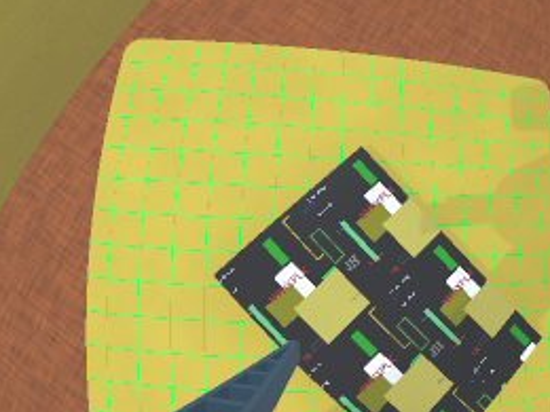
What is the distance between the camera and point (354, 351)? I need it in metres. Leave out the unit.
0.32

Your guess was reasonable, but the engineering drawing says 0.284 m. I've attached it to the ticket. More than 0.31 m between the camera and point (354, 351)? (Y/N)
N

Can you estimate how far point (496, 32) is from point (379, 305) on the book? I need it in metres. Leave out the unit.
0.281

